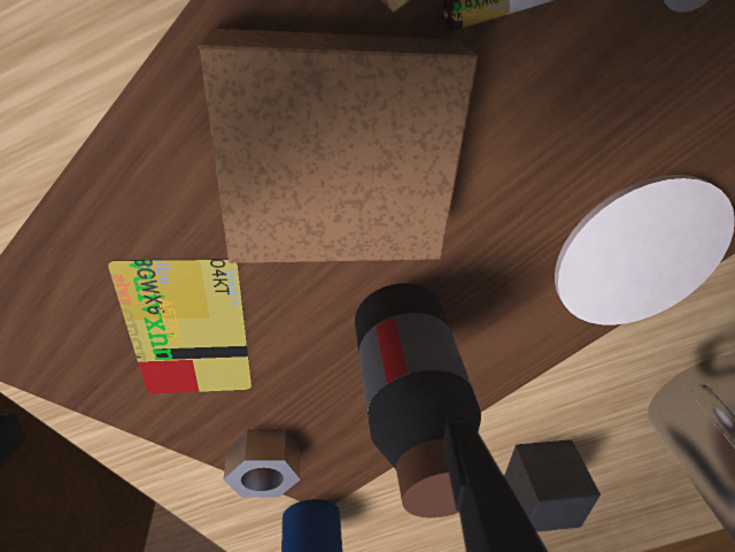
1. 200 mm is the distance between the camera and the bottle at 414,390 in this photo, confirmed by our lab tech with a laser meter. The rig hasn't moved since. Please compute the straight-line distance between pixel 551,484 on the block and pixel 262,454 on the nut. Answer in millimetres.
203 mm
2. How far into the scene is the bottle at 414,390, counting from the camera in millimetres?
200 mm
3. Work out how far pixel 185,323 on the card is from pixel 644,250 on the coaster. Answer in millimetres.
250 mm
